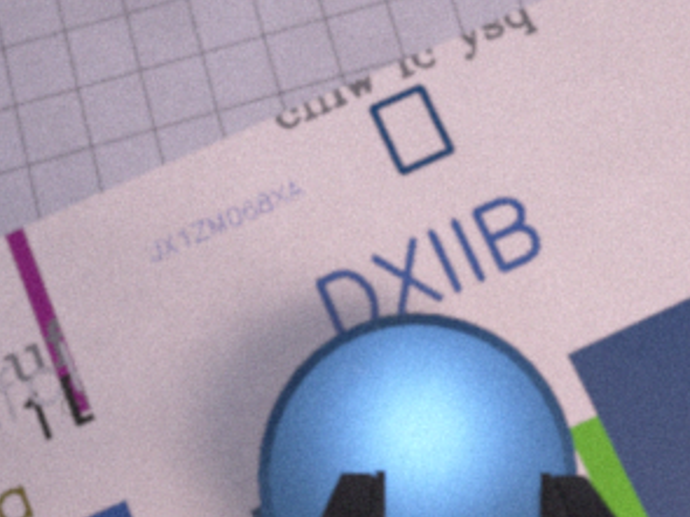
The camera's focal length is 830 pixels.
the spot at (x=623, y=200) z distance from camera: 26 cm
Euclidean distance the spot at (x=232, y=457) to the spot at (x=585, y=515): 14 cm
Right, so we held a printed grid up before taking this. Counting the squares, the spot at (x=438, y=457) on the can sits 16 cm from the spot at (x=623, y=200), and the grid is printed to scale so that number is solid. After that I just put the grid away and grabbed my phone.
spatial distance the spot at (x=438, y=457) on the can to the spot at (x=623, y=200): 16 cm
